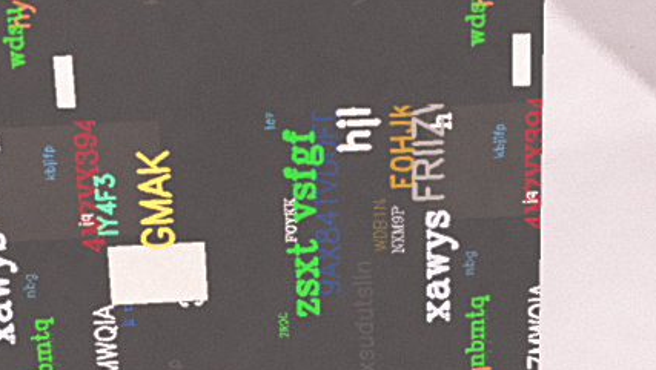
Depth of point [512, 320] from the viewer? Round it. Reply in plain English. Depth: 35 centimeters.
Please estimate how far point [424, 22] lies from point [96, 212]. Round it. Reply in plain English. That's roughly 5 centimeters.
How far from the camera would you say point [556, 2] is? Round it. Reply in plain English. Looks like 64 centimeters.
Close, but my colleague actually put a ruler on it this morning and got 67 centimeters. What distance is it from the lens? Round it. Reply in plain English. The depth is 67 centimeters.
